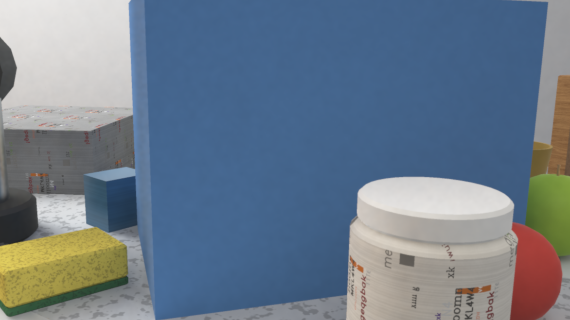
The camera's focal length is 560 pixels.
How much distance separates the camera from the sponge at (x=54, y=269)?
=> 39.7 cm
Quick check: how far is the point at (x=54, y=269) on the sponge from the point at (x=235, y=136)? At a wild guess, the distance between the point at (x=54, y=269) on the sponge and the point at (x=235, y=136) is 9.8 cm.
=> 16.2 cm
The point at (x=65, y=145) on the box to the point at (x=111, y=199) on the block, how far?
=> 16.8 cm
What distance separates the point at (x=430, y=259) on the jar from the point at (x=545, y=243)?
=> 14.7 cm
